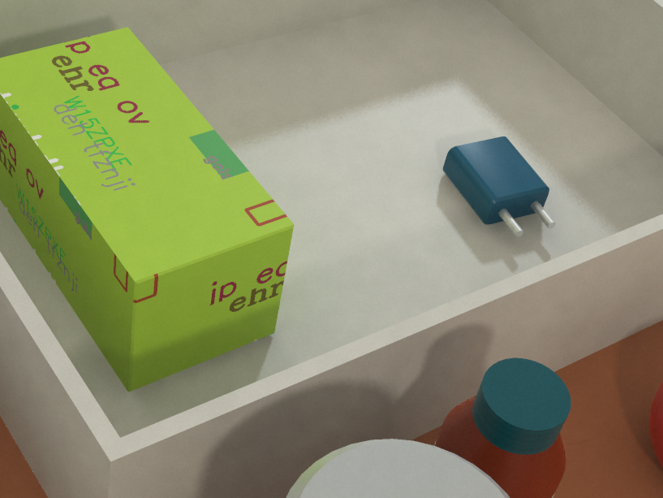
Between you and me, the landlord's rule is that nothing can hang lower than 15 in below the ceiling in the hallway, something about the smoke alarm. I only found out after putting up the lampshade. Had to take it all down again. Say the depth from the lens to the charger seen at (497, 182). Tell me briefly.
Maybe 23.7 in.
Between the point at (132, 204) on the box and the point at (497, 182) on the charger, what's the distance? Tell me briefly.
I'd say 7.8 in.
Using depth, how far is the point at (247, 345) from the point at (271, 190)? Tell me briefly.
Roughly 3.9 in.
